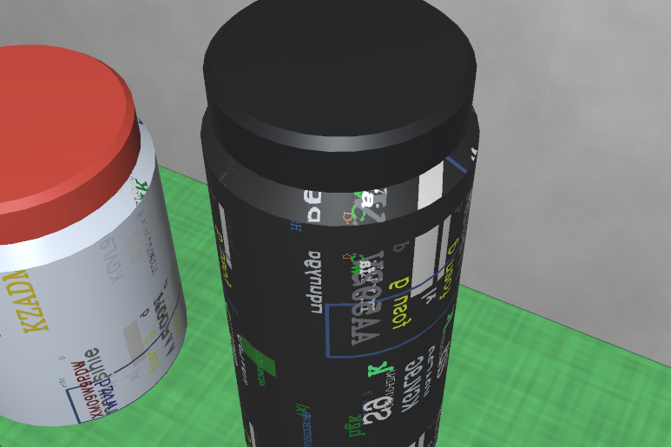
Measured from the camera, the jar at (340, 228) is 190 mm away.
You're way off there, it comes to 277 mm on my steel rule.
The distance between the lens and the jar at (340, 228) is 277 mm.
